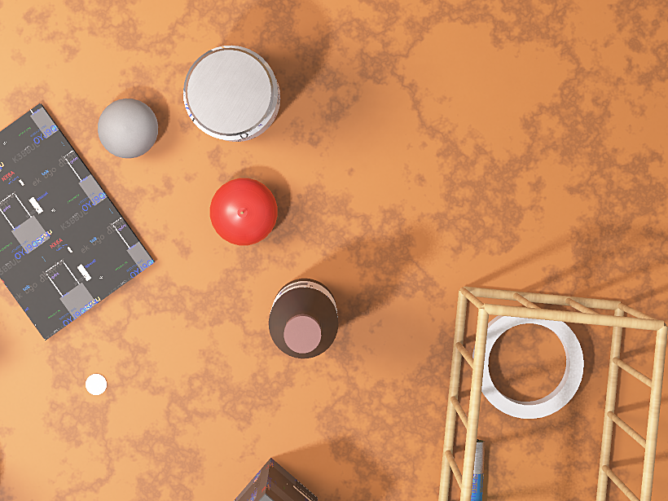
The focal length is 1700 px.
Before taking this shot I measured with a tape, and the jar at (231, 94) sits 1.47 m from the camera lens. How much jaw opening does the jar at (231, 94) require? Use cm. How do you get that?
Distance from the camera ≈ 147.0 cm (your figure)
Endpoints: (183, 93), (279, 93)
Apparent size = 279 - 183 = 96 px
True size = distance from the camera × apparent size / focal length = 147.0 × 96 / 1700 = 8.3 cm
